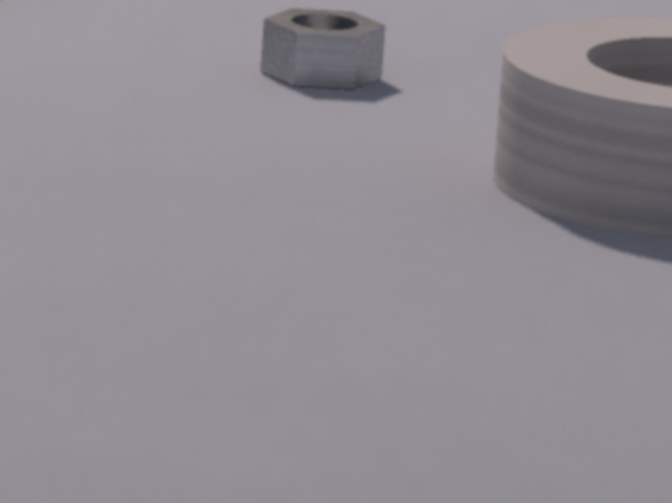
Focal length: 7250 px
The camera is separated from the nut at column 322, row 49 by 43 inches.
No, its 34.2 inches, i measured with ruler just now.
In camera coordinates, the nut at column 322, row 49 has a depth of 34.2 inches.
